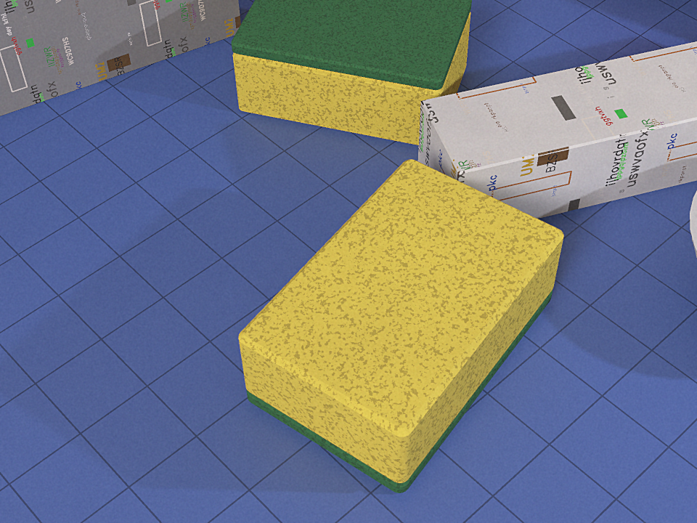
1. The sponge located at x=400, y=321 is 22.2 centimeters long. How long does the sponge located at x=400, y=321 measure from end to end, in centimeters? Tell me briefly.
According to the information above, 22.2 centimeters.
